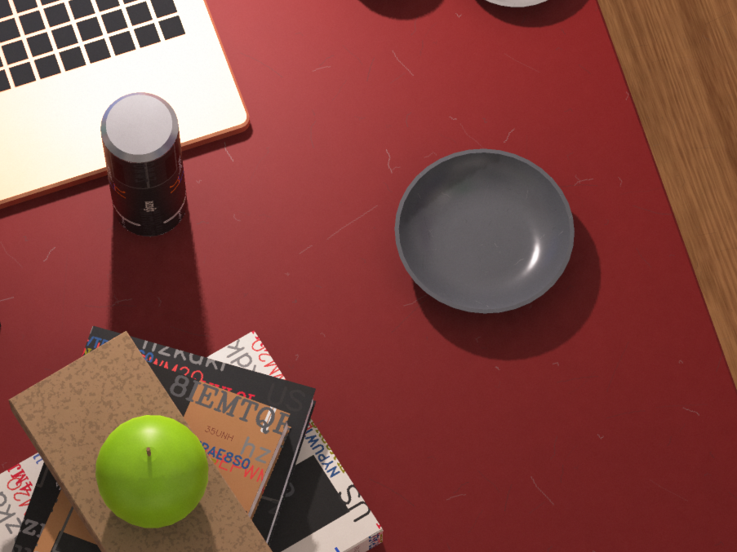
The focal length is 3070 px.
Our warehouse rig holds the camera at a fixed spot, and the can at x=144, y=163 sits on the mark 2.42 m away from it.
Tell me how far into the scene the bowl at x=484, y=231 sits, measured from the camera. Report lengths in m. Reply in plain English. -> The camera is 2.56 m from the bowl at x=484, y=231.
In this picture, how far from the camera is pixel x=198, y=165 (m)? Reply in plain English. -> 2.58 m from the camera.
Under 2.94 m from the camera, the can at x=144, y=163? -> Yes.
